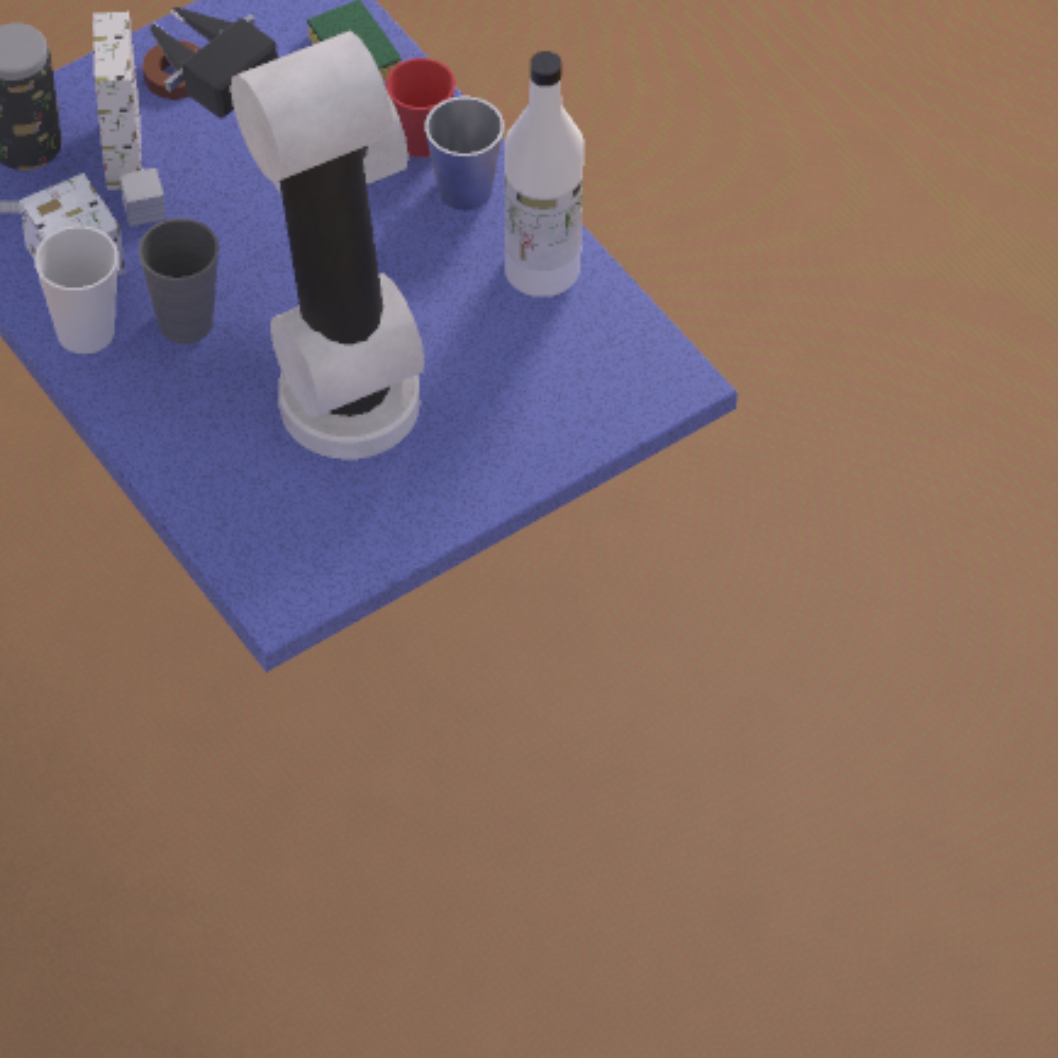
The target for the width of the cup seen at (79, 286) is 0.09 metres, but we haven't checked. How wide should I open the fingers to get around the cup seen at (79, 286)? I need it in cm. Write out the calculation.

Distance ~ 392.9 cm
Endpoints: (42, 290), (115, 290)
Size in pixels = 115 - 42 = 73 px
Focal length ~ 4070 px
True size = distance * size in pixels / focal length = 392.9 * 73 / 4070 = 7.0 cm
